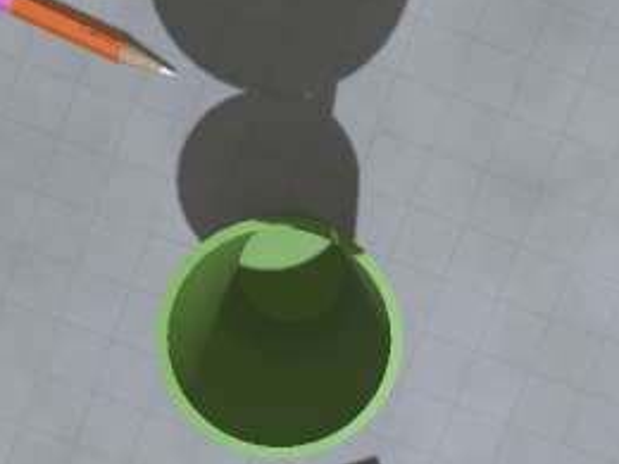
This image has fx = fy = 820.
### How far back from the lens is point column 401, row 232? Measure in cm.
30.9

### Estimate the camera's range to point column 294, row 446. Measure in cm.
22.4

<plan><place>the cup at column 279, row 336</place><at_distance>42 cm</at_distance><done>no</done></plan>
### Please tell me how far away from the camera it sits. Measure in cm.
29.8

